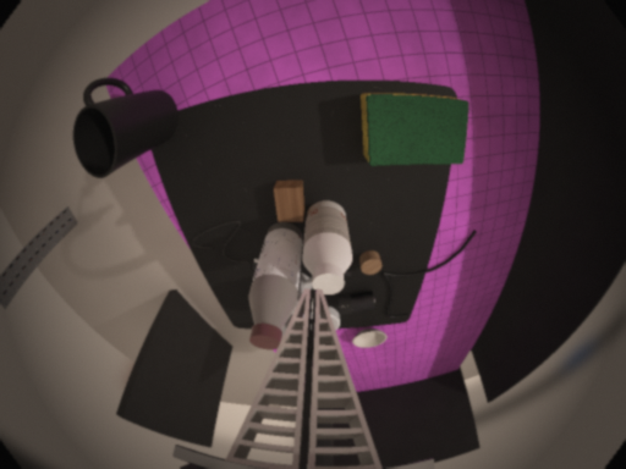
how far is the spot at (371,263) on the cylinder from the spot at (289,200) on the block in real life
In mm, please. Straight line: 151 millimeters.
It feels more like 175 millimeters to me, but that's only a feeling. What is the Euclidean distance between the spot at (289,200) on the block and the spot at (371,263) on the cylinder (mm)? My estimate is 151 millimeters.
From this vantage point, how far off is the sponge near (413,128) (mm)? 201 millimeters, roughly.
